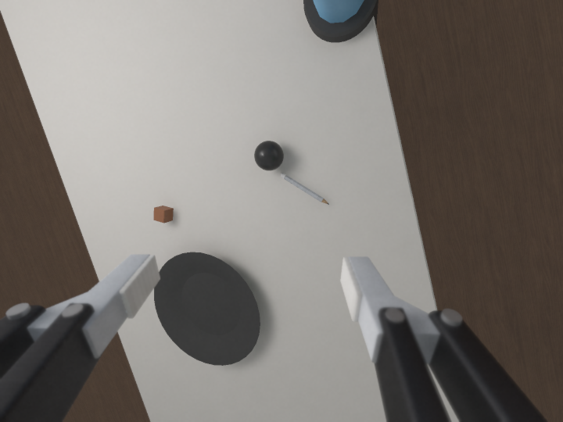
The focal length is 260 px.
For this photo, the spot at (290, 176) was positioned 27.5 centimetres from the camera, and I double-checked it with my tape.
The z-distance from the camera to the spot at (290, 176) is 27.5 centimetres.
